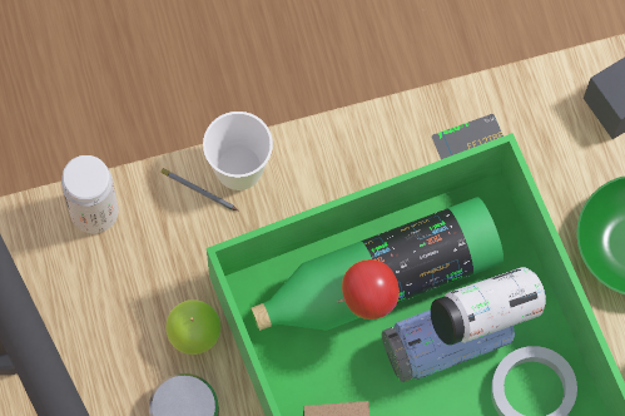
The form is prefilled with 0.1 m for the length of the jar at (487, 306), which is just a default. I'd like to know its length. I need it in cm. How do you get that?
Depth ≈ 270.9 cm
Edges: (434, 325), (542, 287)
Size in the image = √((542 − 434)² + (325 − 287)²) = 114 px
Focal length ≈ 2280 px
Physical size = depth × size in the image / focal length = 270.9 × 114 / 2280 = 13.5 cm
